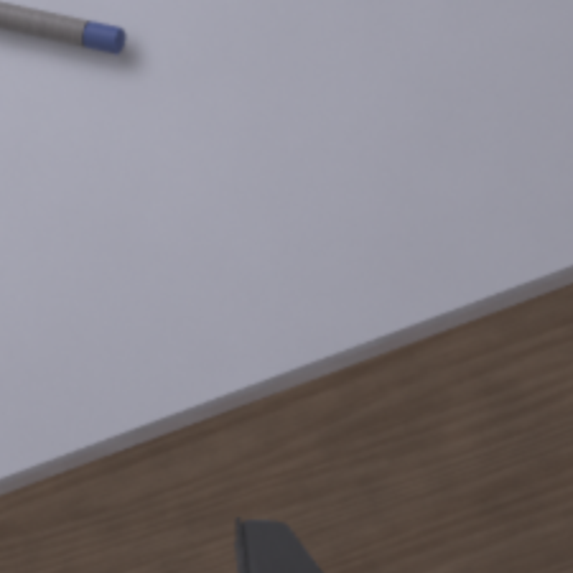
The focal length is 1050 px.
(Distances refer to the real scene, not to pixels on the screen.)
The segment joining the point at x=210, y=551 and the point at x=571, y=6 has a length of 1012mm.
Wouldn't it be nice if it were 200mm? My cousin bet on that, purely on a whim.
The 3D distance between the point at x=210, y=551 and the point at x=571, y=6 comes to 1012mm.
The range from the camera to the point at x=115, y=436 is 379mm.
